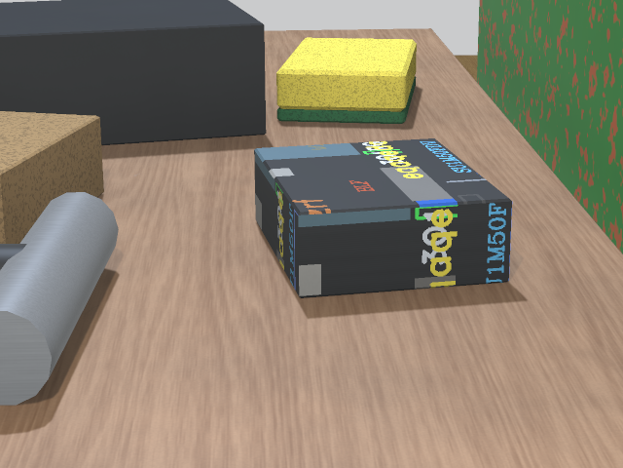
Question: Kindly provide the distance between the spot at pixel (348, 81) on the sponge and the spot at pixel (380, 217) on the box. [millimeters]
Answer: About 241 mm apart.

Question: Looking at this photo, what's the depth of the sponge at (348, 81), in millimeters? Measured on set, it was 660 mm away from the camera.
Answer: You said it's 660 mm.

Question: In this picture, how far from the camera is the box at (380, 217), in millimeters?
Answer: 426 mm from the camera.

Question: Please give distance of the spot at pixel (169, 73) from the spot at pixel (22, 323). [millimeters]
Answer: 293 mm

